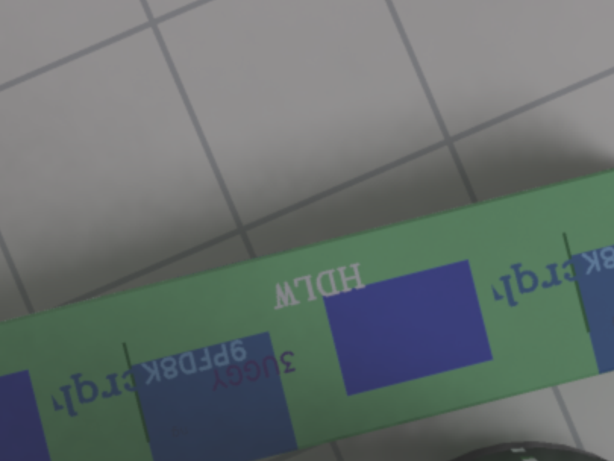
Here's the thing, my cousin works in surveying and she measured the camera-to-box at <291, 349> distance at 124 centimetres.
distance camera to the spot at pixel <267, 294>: 124 centimetres
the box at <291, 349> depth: 124 centimetres
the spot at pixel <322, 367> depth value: 124 centimetres
